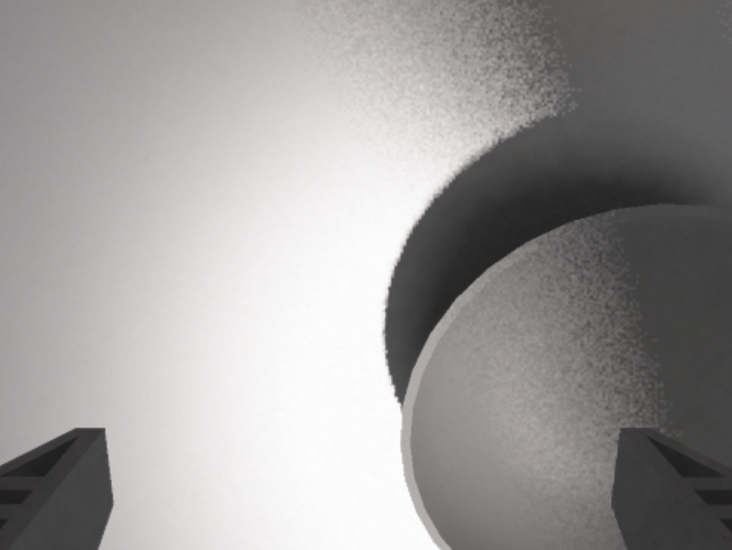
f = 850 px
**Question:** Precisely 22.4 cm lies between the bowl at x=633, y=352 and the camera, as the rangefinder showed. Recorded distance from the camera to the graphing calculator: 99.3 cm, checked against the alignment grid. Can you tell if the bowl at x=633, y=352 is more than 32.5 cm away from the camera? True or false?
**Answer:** False

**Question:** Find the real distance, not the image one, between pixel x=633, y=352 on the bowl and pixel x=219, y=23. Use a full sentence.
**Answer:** The Euclidean distance from pixel x=633, y=352 on the bowl to pixel x=219, y=23 measures 13.4 cm.

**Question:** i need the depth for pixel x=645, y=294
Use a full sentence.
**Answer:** Measured from the camera, pixel x=645, y=294 is 21.8 cm away.

